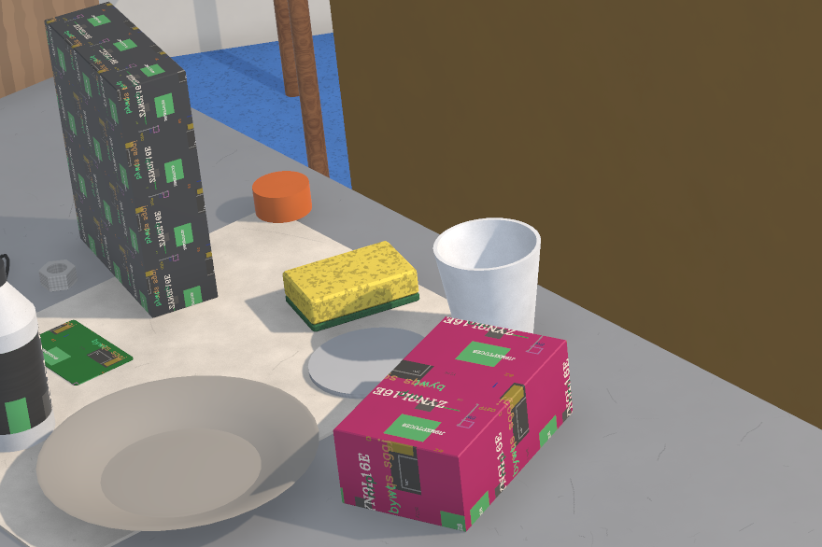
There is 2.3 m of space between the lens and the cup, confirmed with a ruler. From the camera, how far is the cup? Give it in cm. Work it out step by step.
Depth = 230.0 cm (from the question)
Answer: 230.0 cm
